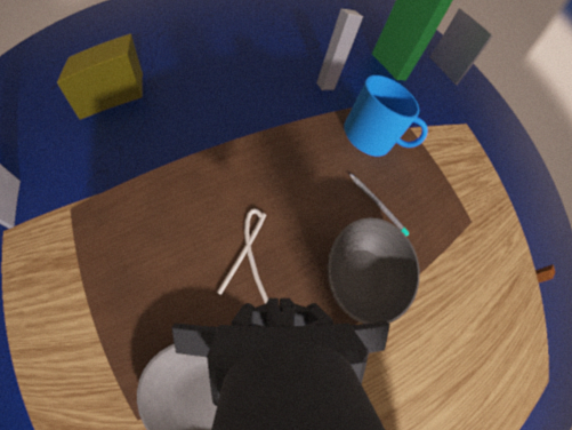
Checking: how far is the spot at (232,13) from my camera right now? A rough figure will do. about 181 cm
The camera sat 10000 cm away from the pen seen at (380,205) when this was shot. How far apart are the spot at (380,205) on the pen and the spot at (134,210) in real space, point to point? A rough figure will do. about 34 cm
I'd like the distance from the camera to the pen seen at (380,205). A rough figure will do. About 33 cm, going by the photo. Is 10000 cm a typo?
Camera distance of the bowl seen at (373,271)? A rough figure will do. about 29 cm
